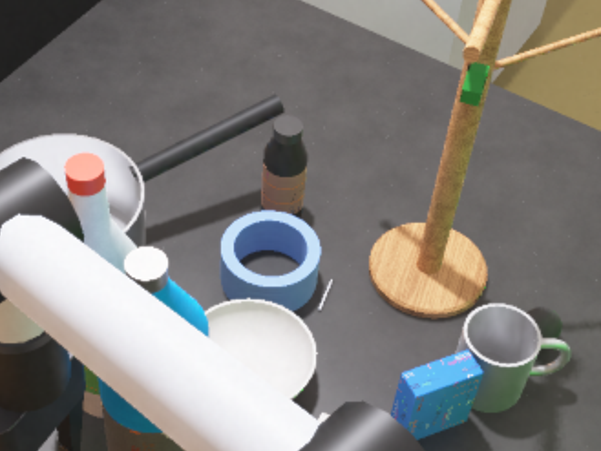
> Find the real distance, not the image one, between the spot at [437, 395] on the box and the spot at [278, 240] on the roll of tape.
Approx. 27.4 cm
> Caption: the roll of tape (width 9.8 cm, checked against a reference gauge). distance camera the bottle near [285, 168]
Approx. 113.9 cm
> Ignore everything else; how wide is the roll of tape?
9.8 cm
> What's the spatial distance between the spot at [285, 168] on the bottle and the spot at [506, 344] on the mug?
Approx. 28.6 cm
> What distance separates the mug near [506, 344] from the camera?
Approx. 109.2 cm
